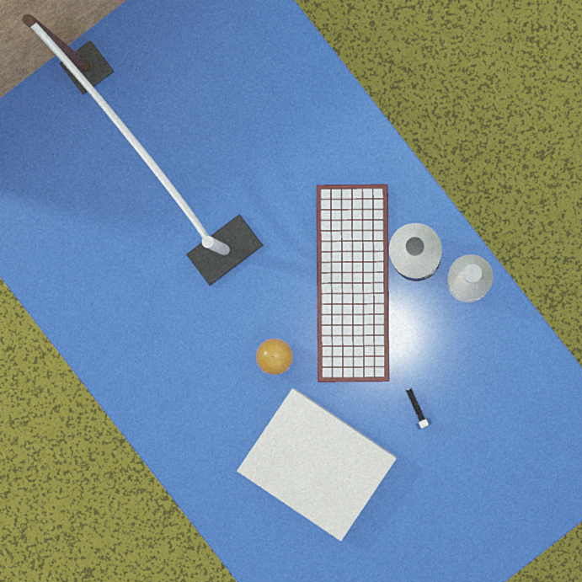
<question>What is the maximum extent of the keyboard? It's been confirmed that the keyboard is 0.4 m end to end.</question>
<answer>0.4 m.</answer>
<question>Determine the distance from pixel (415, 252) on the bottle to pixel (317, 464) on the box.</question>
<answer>About 0.55 m.</answer>
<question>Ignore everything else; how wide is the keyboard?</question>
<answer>About 0.15 m.</answer>
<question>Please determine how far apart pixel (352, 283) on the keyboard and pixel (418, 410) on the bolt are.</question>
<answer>About 0.29 m.</answer>
